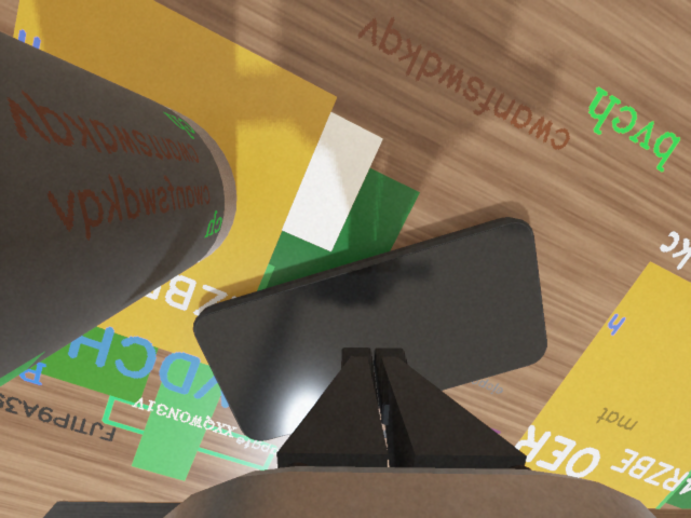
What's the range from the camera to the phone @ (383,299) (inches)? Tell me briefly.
The depth of the phone @ (383,299) is 5.1 in.
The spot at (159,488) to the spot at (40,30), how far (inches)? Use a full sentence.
A straight line from the spot at (159,488) to the spot at (40,30) would be 8.4 in long.
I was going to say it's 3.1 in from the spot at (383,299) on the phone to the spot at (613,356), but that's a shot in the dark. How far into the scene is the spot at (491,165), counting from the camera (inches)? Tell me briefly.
The spot at (491,165) sits 4.9 in from the camera.
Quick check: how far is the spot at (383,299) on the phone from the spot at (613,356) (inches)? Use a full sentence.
Measured point to point, the spot at (383,299) on the phone and the spot at (613,356) are 5.1 in apart.
